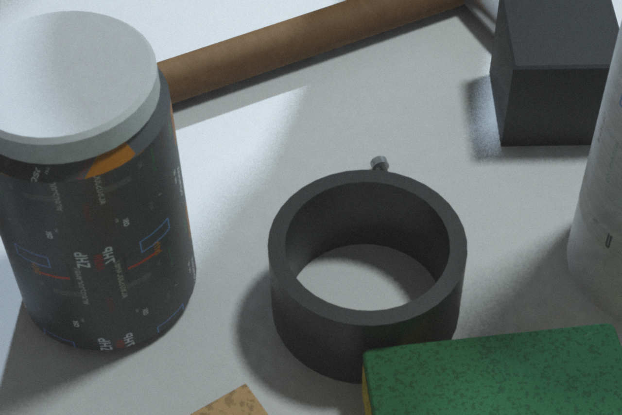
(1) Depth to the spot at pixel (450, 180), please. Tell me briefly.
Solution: 61.9 cm.
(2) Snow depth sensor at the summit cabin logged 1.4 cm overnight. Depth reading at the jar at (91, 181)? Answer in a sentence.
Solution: I'd estimate 45.8 cm.
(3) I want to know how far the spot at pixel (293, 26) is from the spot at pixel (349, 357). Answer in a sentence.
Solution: I get 22.5 cm.
